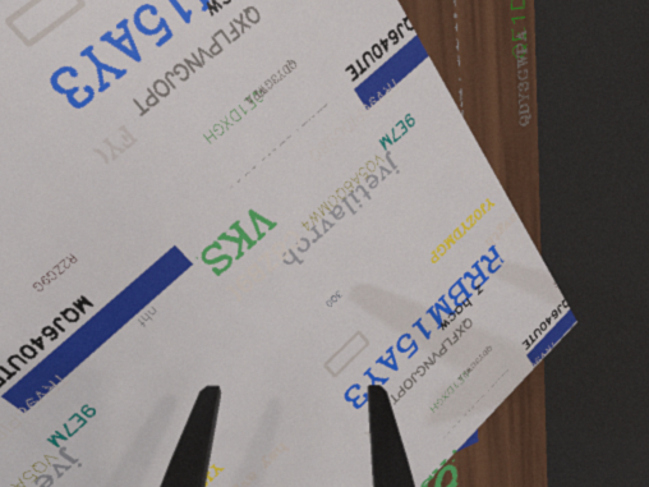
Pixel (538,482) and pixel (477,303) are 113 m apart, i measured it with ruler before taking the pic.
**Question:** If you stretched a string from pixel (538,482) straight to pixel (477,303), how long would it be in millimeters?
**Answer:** It looks closer to 113mm, so I'd double-check that 113 m.

